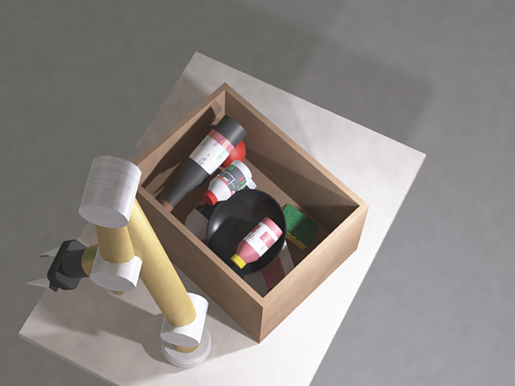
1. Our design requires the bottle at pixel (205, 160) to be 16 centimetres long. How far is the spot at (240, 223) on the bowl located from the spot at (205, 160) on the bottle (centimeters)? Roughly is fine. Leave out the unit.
15
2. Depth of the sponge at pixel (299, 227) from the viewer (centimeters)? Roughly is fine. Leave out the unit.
238
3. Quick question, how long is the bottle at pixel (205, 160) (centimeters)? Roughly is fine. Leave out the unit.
23
